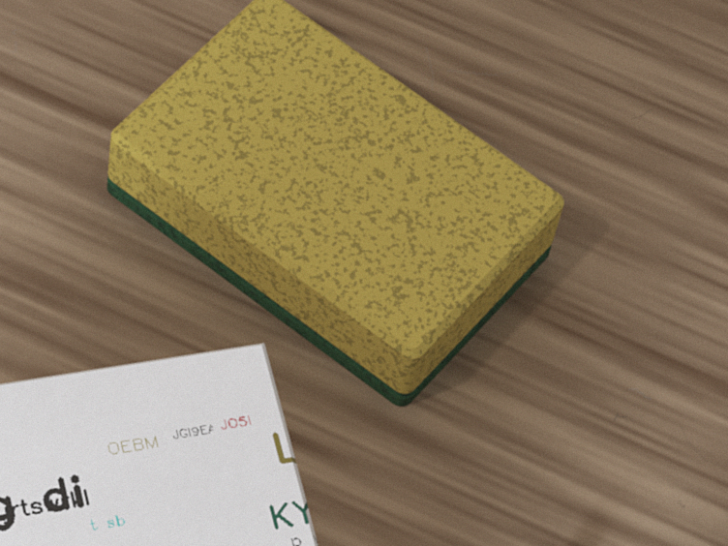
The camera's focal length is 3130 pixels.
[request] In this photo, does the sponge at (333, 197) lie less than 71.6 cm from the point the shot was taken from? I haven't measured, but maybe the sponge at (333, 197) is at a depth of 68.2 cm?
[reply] No
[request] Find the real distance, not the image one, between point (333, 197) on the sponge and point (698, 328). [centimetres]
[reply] 11.1 cm
